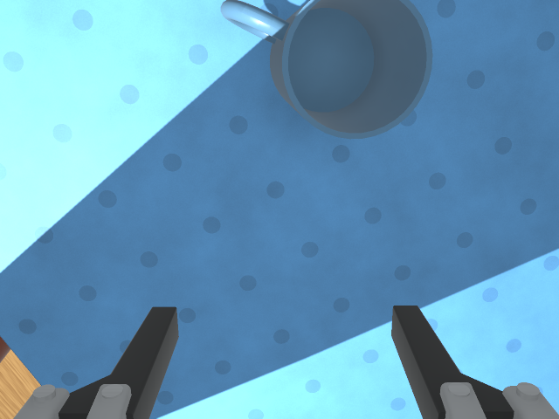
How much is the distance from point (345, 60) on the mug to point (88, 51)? 173 mm
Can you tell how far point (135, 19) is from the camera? 342 mm
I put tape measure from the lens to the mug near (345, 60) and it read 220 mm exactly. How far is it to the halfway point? 110 mm
